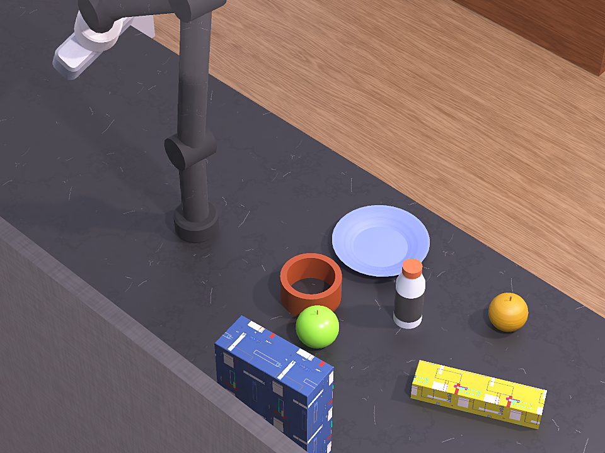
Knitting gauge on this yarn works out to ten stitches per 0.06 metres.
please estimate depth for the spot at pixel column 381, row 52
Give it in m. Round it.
Depth: 3.5 metres.
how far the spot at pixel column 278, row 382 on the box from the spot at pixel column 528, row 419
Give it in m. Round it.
About 0.4 metres apart.
